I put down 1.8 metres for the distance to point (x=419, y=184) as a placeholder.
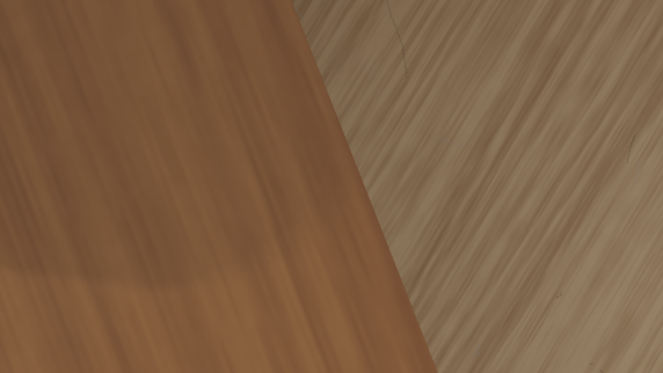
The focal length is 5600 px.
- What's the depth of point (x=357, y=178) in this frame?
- Estimated at 1.49 metres.
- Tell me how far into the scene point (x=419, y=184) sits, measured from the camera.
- Maybe 1.7 metres.
